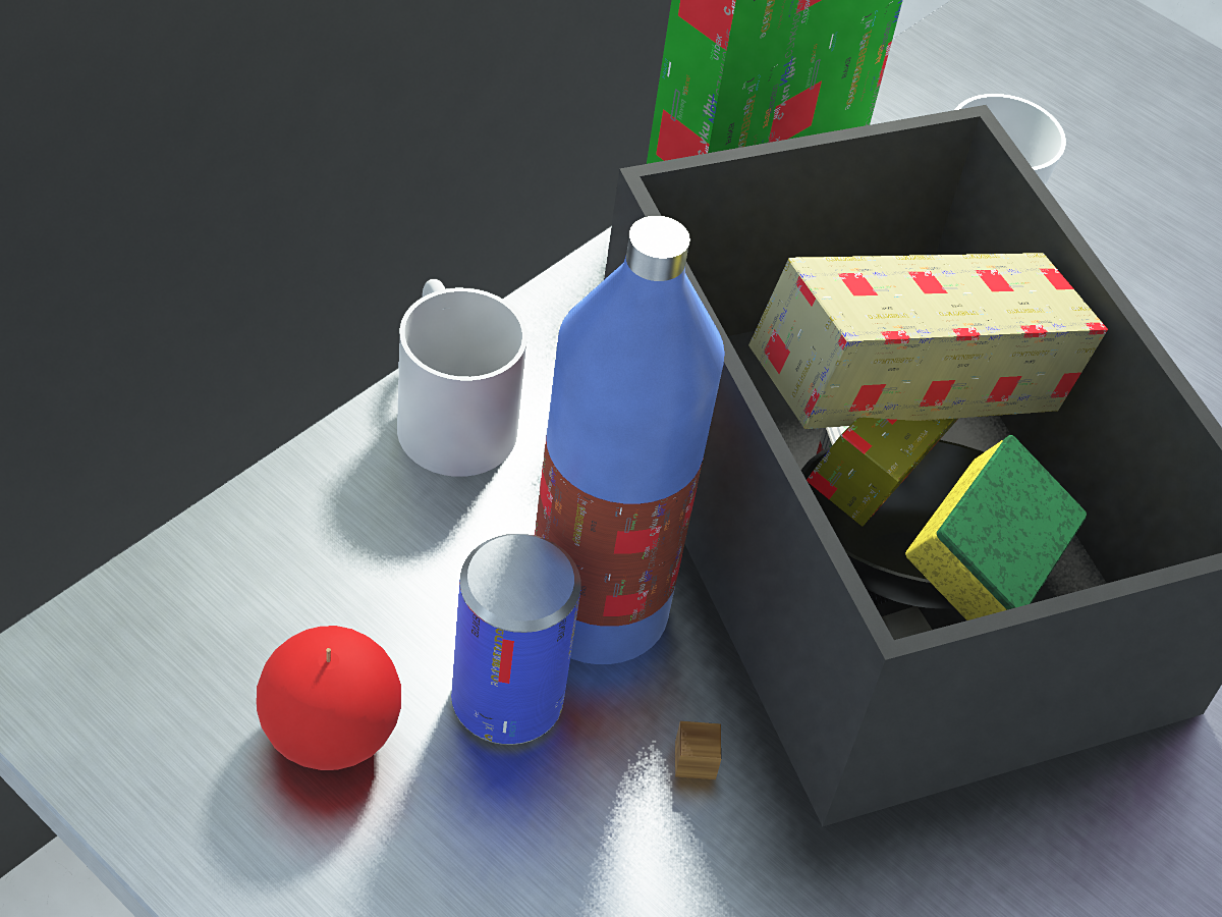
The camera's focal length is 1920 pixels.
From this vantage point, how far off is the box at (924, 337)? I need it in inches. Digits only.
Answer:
42.8
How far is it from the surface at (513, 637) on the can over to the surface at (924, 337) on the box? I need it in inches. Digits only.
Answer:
11.3
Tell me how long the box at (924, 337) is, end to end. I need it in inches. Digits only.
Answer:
8.4
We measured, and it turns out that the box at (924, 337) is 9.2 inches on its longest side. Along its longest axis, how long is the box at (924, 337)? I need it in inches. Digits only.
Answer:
9.2
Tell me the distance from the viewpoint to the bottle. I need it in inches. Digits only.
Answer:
42.8
